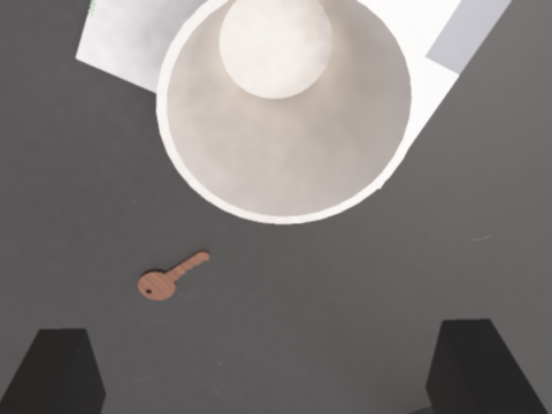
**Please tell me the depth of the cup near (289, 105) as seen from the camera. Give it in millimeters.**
Approximately 236 millimetres.

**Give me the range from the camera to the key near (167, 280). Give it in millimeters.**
Approximately 314 millimetres.

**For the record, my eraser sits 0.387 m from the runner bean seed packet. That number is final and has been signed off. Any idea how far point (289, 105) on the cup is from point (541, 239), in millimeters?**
Approximately 189 millimetres.

